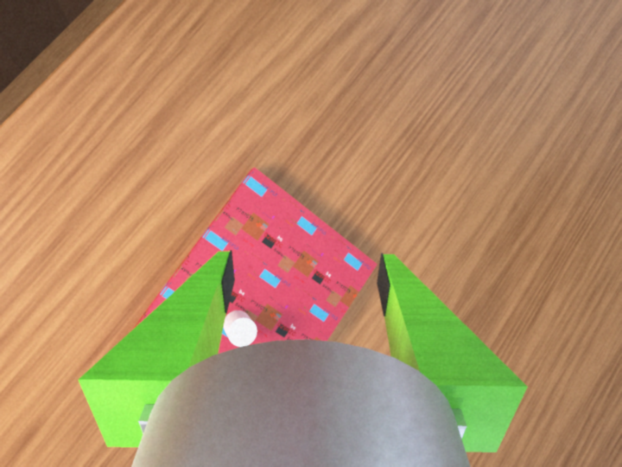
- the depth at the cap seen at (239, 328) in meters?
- 0.341 metres
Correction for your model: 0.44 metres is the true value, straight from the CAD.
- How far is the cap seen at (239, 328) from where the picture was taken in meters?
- 0.44 metres
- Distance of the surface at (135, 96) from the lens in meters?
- 0.451 metres
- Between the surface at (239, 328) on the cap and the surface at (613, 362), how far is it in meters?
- 0.663 metres
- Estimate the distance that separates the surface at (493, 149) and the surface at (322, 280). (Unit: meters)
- 0.327 metres
